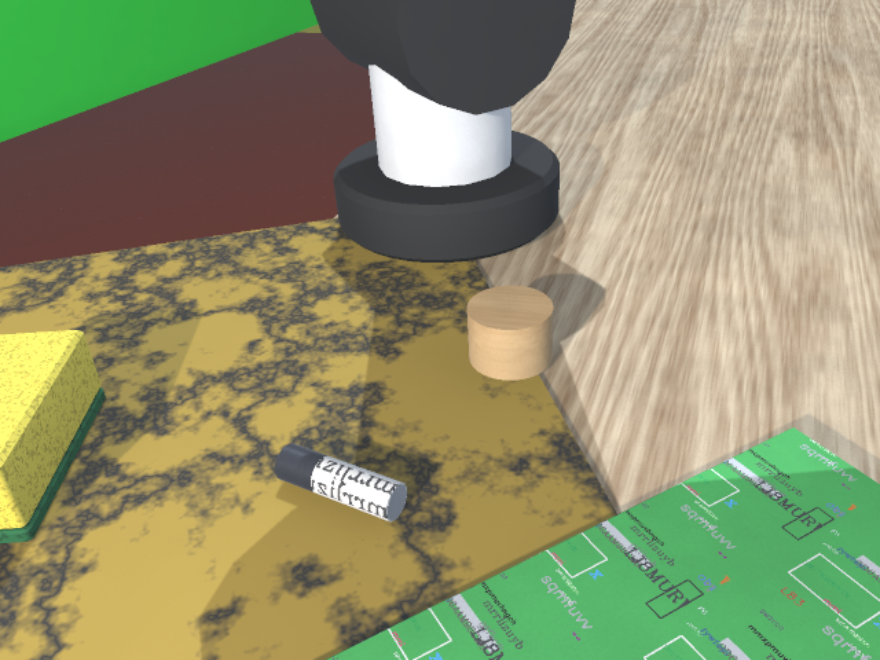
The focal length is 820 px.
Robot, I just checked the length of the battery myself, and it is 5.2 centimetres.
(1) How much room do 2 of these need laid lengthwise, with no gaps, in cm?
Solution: 10.4 centimetres
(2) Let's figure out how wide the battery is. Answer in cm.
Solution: Roughly 1.4 centimetres
